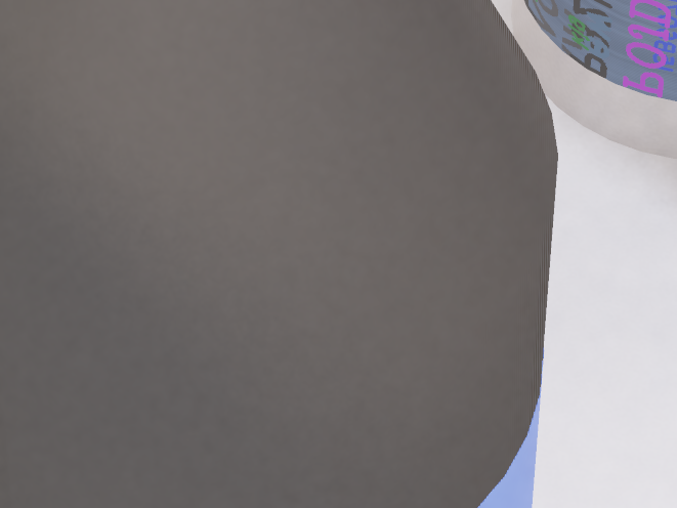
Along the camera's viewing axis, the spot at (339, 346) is 429 mm out.
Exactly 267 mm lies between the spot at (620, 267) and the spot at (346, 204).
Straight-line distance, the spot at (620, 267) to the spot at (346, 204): 267 mm.
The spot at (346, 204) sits 422 mm from the camera.
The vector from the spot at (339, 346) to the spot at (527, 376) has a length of 41 mm.
